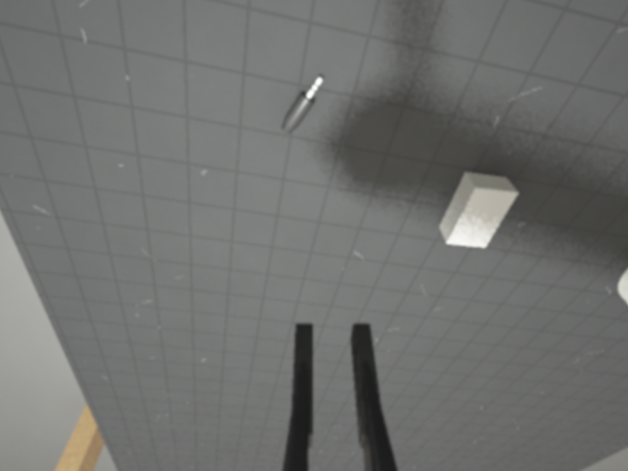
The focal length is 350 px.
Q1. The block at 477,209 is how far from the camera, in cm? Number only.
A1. 25.6

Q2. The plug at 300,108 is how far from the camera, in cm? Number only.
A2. 21.9

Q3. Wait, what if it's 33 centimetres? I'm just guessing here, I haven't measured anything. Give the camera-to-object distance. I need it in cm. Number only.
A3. 21.9

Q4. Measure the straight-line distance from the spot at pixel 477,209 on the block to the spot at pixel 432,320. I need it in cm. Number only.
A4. 16.3

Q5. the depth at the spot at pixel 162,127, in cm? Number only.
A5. 23.6

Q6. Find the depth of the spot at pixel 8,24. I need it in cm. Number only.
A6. 19.7

